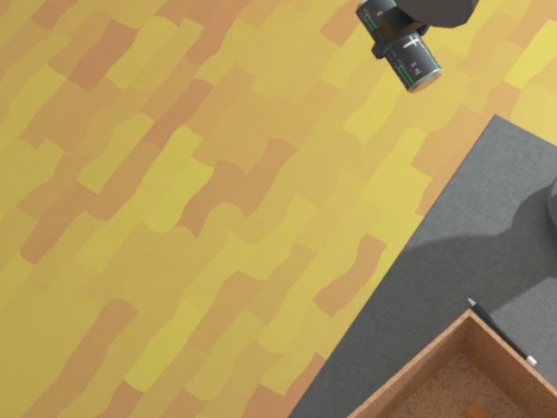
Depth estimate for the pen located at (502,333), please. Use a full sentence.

The distance from the camera to the pen located at (502,333) is 1.75 m.

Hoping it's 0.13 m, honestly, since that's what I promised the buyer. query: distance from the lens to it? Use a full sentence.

The camera is separated from the pen located at (502,333) by 1.75 m.

